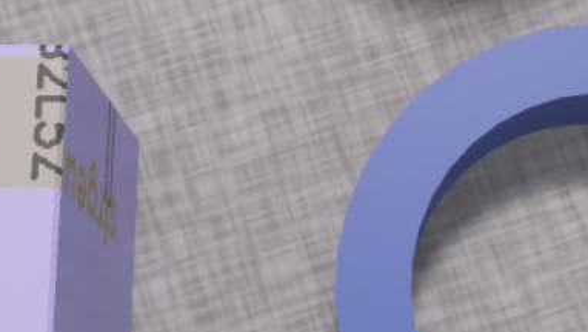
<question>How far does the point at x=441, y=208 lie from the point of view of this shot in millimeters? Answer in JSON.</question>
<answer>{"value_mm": 279}</answer>
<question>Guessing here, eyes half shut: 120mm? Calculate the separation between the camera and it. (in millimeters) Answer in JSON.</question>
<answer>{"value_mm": 279}</answer>
